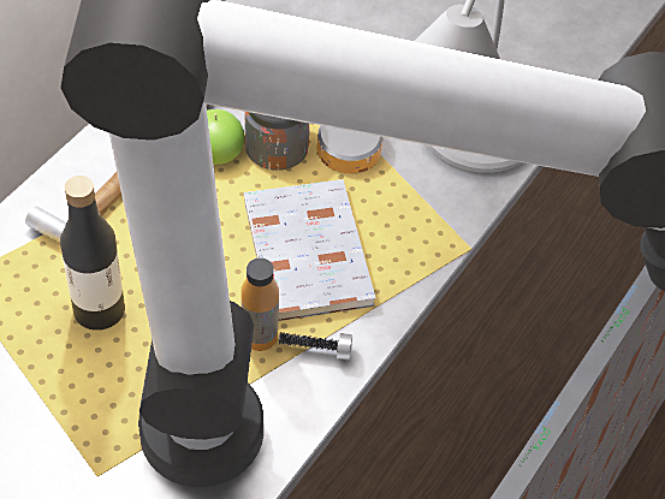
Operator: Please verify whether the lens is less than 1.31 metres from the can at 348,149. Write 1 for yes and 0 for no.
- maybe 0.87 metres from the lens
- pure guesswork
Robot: 0
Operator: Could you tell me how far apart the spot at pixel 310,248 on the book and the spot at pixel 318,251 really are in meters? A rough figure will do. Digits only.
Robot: 0.01
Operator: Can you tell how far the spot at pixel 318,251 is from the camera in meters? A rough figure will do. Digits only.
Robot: 1.66
